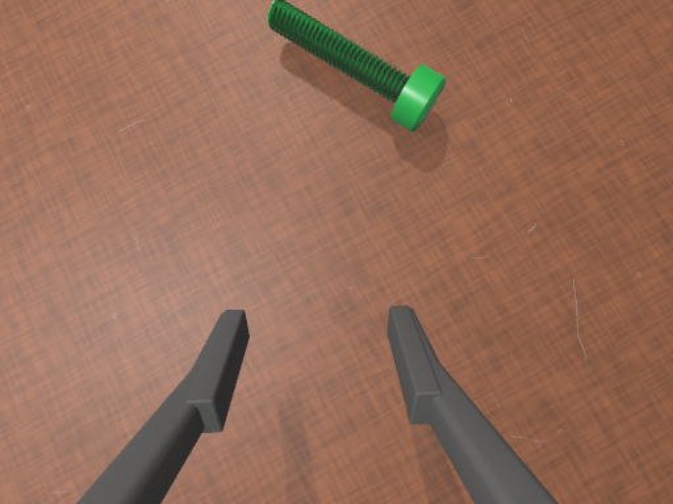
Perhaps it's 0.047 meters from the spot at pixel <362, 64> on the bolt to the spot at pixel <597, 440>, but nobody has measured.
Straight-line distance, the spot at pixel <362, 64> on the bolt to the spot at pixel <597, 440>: 0.234 meters.
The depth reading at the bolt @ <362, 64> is 0.163 meters.
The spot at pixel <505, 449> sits 0.075 meters from the camera.
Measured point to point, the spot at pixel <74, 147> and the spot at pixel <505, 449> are 0.253 meters apart.
